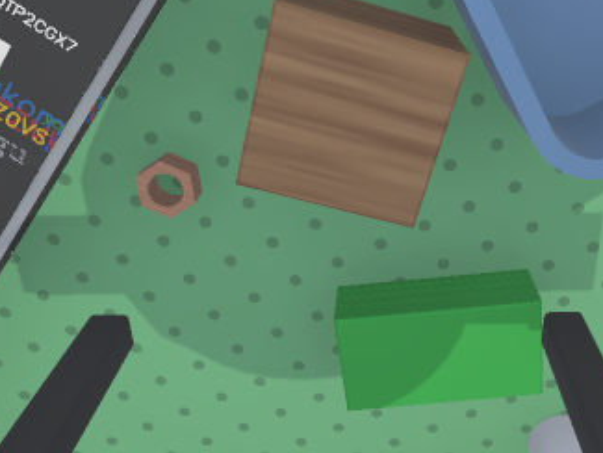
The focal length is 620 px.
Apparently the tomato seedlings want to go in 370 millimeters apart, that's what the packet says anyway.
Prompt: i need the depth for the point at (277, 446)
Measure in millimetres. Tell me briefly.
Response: It's about 195 millimeters away.

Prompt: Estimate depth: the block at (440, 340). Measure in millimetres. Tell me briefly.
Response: Its depth is about 152 millimeters.

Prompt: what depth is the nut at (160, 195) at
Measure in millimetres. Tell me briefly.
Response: Somewhere near 158 millimeters.

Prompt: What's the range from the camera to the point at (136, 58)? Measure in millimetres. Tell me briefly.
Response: That's 146 millimeters.

